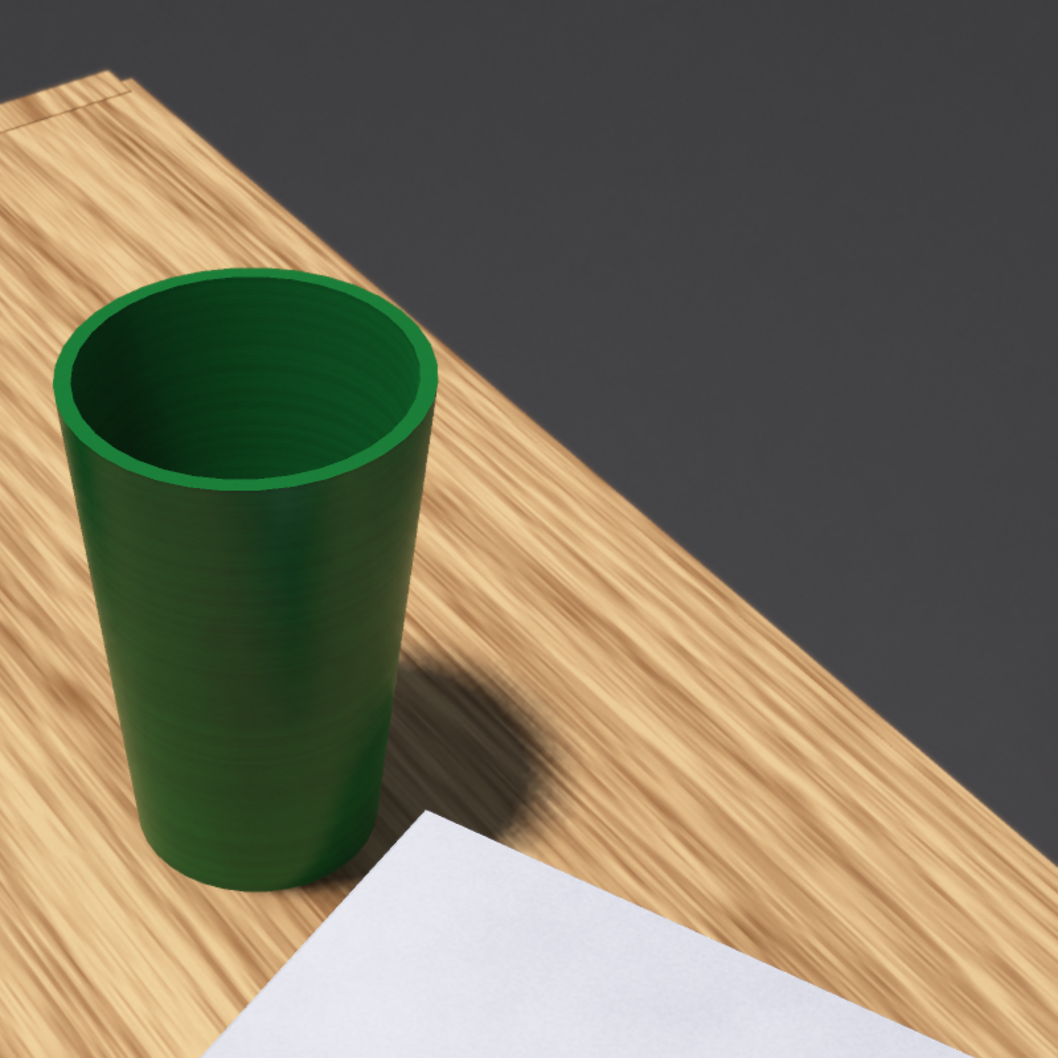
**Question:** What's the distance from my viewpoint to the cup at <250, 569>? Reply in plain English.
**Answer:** Depth: 18.6 in.

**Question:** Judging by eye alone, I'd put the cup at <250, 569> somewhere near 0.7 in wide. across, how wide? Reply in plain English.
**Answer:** Somewhere near 2.2 in.

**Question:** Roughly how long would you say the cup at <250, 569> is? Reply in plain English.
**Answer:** It comes to about 4.4 in.

